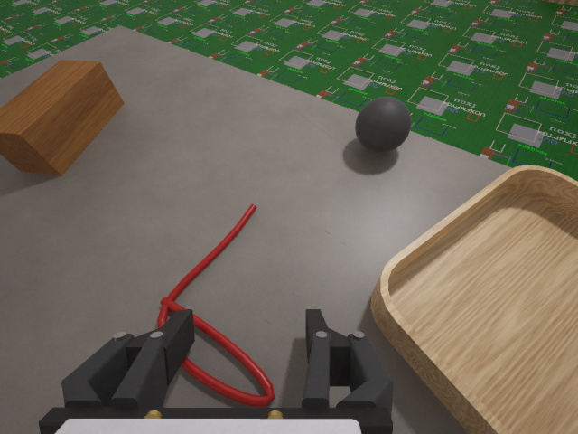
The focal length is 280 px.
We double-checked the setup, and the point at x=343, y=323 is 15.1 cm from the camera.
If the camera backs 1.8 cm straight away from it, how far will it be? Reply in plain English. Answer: That would be 16.9 cm.
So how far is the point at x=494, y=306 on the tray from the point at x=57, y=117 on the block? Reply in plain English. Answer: Straight line: 32 cm.
